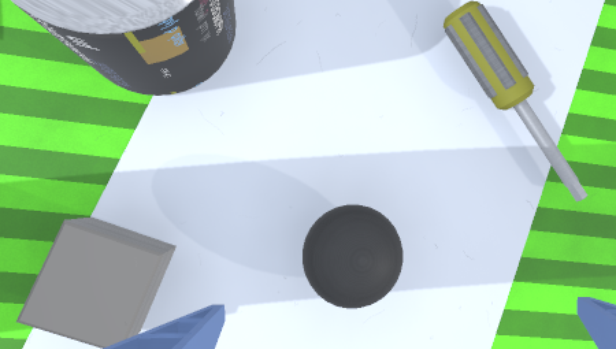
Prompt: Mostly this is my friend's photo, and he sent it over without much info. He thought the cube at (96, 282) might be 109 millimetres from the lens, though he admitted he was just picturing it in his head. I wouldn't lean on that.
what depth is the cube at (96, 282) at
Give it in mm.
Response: about 230 millimetres

